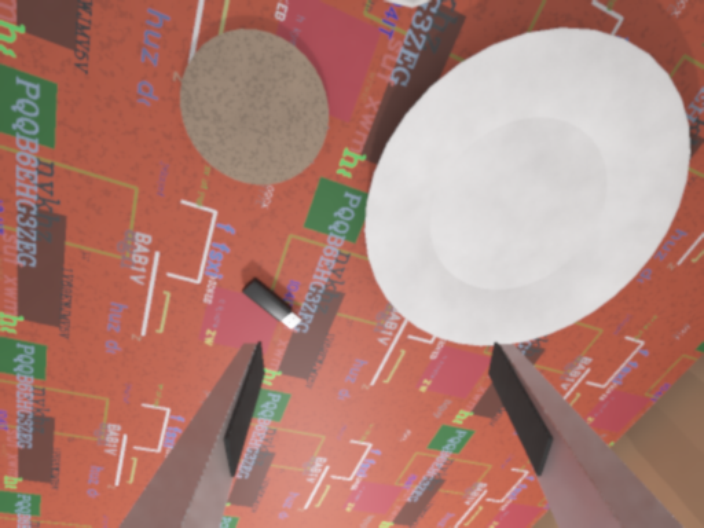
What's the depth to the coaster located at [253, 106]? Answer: The camera is 24.1 cm from the coaster located at [253, 106].
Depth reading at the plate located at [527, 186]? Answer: Its depth is about 28.4 cm.
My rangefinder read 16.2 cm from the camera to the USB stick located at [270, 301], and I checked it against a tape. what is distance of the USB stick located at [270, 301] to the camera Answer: That's 16.2 cm.
